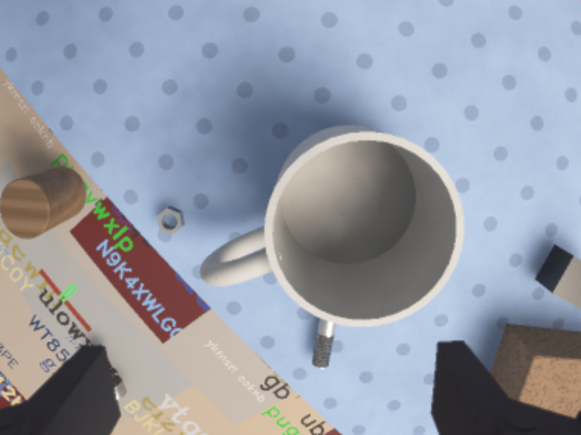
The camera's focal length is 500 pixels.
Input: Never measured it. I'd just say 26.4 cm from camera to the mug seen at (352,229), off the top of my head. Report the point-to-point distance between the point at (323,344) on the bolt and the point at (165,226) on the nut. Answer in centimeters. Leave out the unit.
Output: 10.6
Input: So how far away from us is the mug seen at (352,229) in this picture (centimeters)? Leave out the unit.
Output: 26.1
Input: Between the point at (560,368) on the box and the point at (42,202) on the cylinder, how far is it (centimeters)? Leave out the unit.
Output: 27.8
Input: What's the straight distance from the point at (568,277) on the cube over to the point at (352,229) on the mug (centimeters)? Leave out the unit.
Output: 12.2
